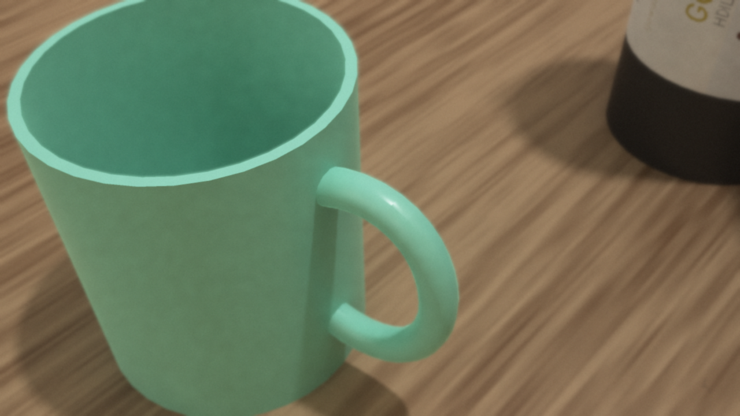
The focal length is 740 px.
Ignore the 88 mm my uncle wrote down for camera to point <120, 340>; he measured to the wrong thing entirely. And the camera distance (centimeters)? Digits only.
20.6
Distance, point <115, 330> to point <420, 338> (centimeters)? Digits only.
8.4
